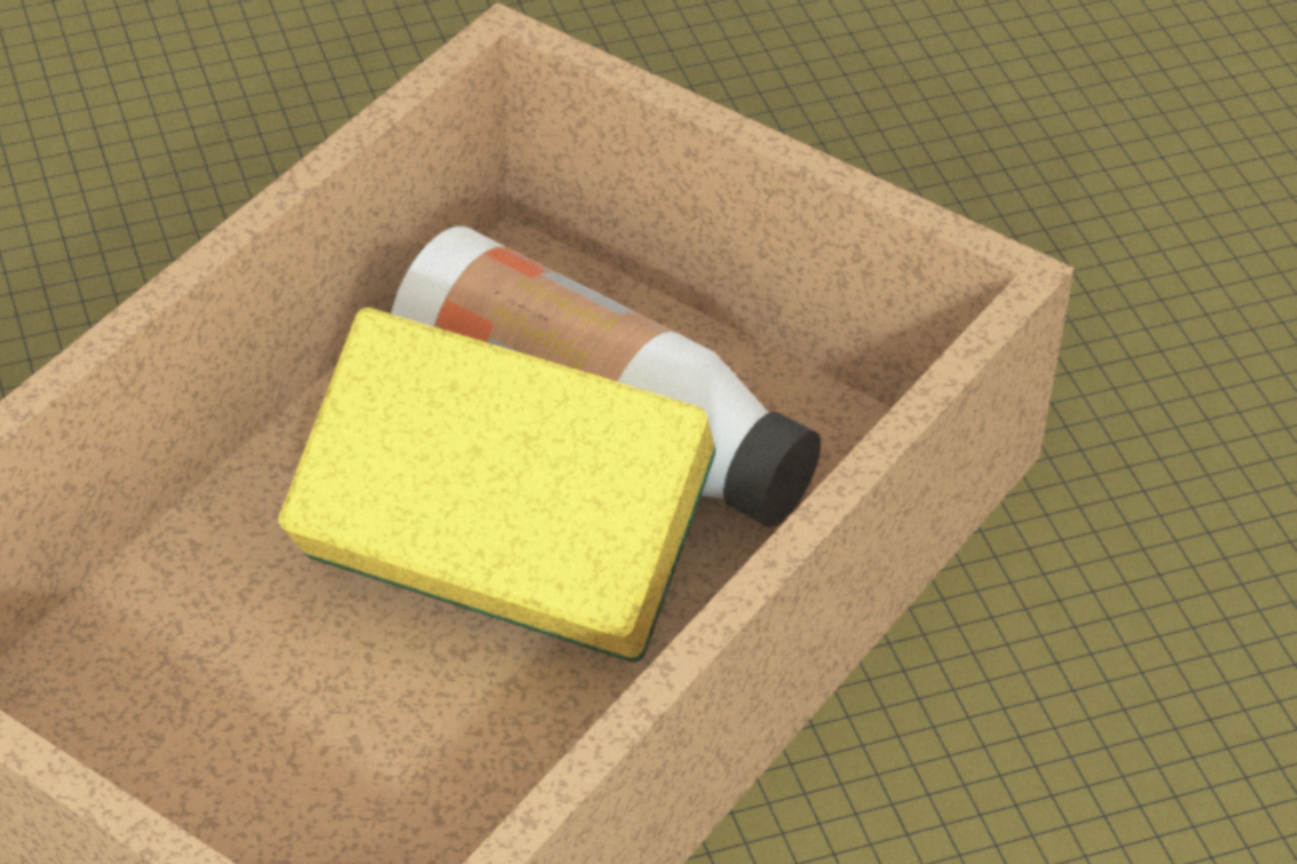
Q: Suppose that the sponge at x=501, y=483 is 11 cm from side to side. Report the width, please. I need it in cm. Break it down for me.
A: Physical size = 11.0 cm (as stated)
So the width is 11.0 cm.
